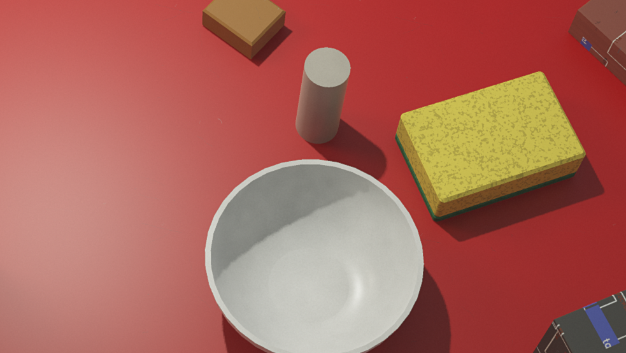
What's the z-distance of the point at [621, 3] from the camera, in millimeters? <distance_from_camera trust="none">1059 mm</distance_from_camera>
926 mm
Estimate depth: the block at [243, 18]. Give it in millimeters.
907 mm
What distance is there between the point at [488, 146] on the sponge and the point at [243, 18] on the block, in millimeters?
174 mm
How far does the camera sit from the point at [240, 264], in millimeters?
838 mm
